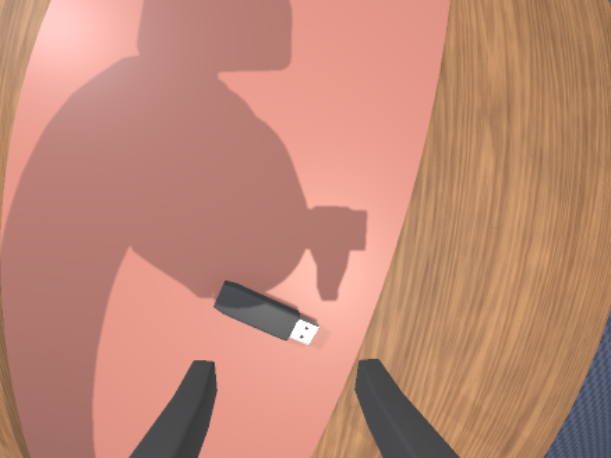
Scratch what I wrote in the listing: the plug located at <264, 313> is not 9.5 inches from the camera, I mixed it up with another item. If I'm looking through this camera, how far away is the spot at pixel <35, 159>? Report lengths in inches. 5.7 inches
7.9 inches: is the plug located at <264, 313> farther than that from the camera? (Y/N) N
